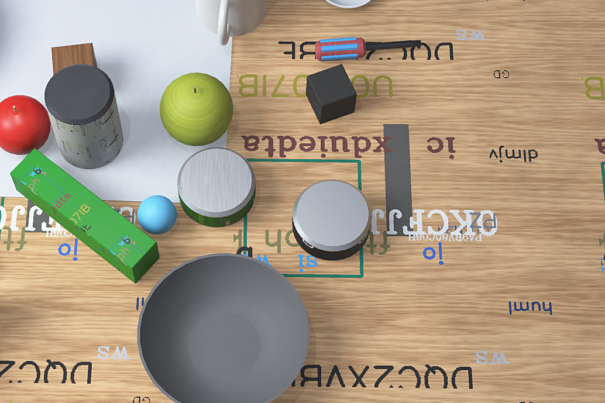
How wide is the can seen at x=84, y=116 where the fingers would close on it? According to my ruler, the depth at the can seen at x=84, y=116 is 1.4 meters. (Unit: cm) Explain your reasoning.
Depth ≈ 140.0 cm (your figure)
Edge pixels: (51, 124), (117, 108)
Size in pixels = √((117 − 51)² + (124 − 108)²) = 68 px
Focal length ≈ 1290 px
True size = depth × size in pixels ÷ focal length = 140.0 × 68 ÷ 1290 = 7.4 cm
